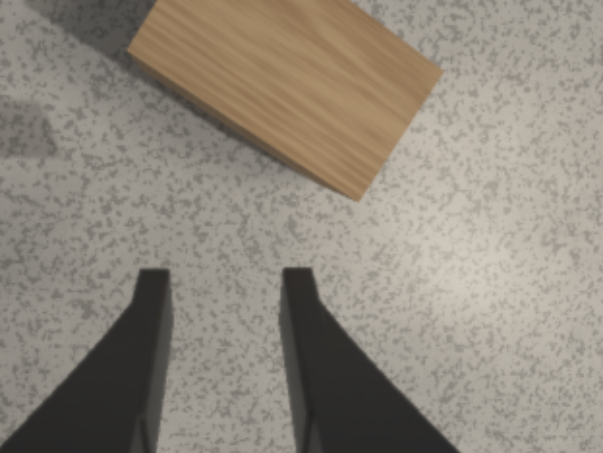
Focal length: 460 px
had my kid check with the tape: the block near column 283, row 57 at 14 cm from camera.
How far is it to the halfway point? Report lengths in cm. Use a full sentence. Going by the figure you gave, it's 7 cm.
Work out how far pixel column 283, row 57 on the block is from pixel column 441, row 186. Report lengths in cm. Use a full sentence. The Euclidean distance from pixel column 283, row 57 on the block to pixel column 441, row 186 measures 10.9 cm.
